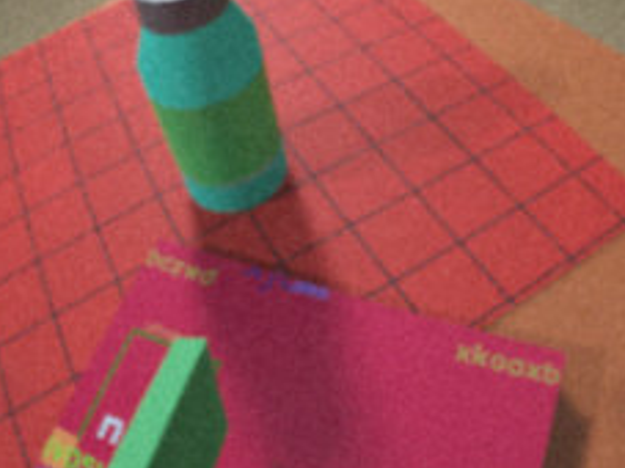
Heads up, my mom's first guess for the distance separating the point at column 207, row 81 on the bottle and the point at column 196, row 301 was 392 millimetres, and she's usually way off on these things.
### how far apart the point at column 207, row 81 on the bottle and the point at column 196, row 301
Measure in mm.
71

